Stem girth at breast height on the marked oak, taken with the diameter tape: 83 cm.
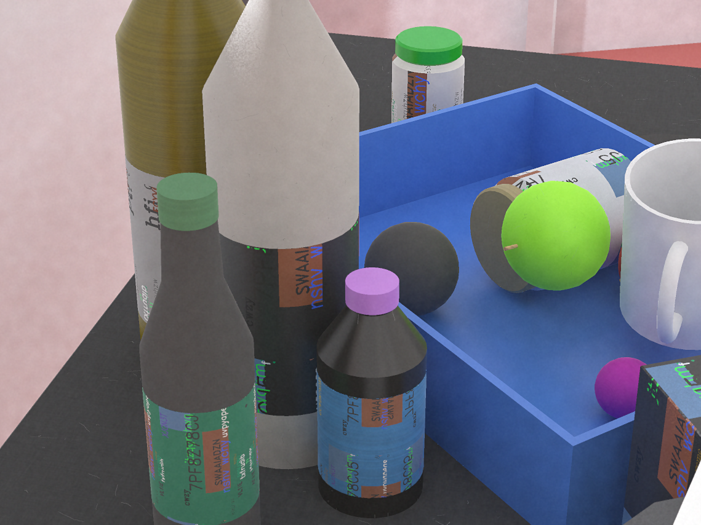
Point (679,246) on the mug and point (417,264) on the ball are 19.2 cm apart.
